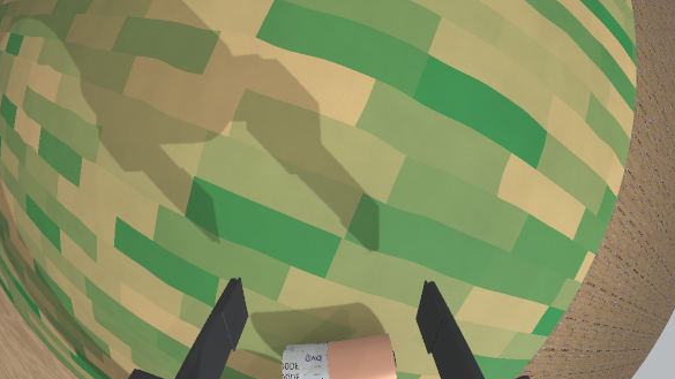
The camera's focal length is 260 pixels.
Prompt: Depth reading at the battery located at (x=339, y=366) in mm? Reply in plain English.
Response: The battery located at (x=339, y=366) has a depth from the camera of 116 mm.

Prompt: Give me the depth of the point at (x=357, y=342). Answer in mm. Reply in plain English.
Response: The camera is separated from the point at (x=357, y=342) by 129 mm.

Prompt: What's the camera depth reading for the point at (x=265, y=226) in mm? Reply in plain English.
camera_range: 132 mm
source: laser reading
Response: The distance from the camera to the point at (x=265, y=226) is 132 mm.

